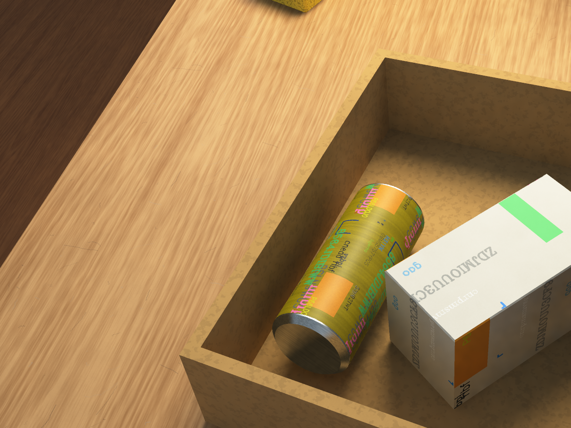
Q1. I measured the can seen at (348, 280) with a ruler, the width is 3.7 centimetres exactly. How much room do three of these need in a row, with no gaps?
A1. 11.1 centimetres

